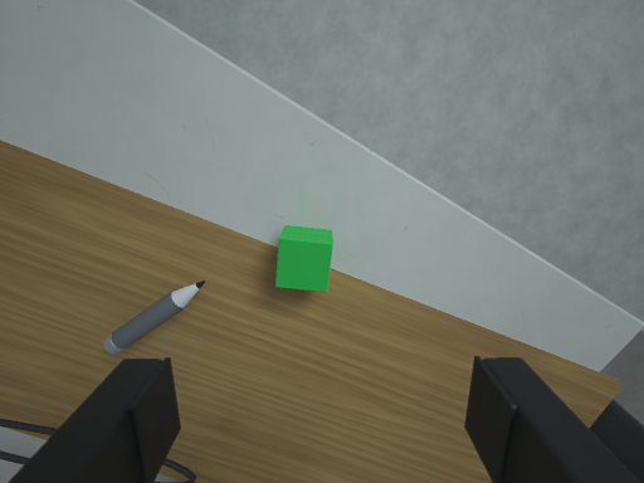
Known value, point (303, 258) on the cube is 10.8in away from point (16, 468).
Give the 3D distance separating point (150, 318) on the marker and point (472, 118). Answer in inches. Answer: I get 37in.
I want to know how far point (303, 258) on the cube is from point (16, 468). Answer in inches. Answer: Straight line: 10.8in.
